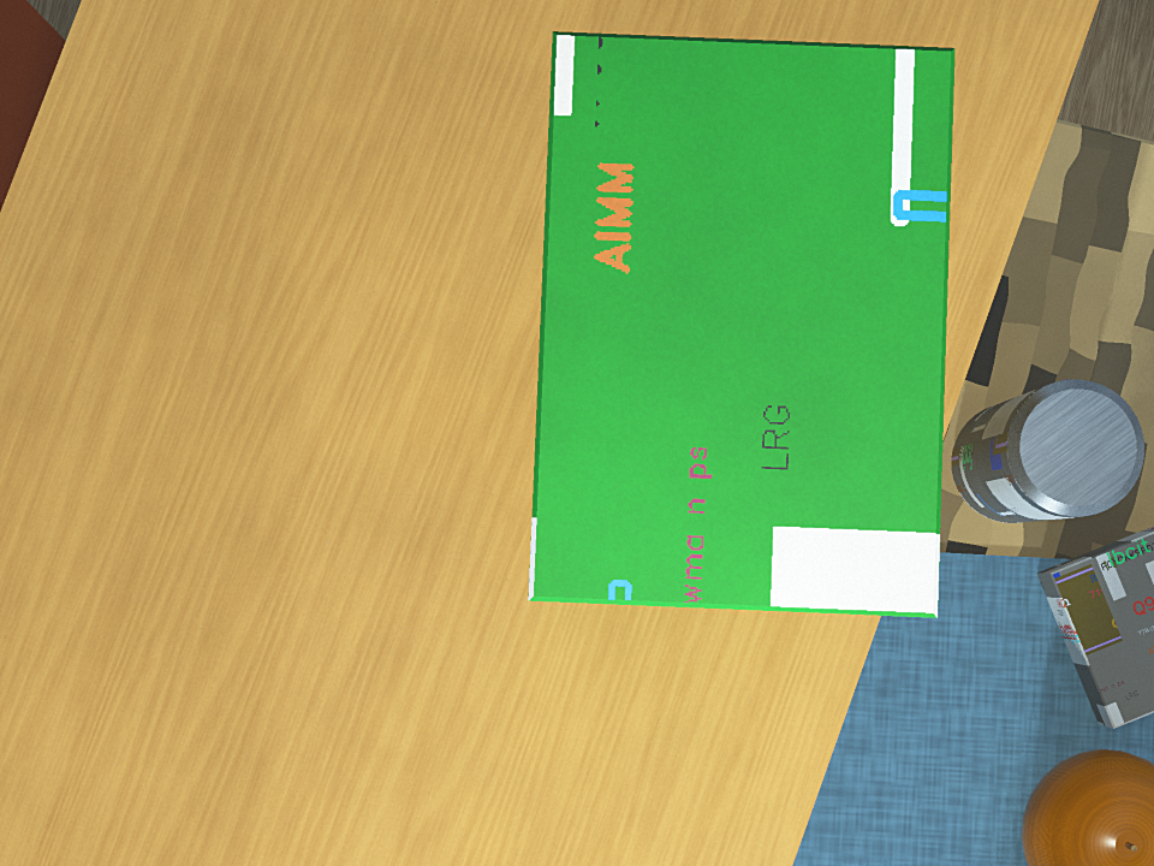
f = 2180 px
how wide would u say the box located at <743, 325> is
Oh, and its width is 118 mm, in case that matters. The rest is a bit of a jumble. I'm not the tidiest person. 118 mm
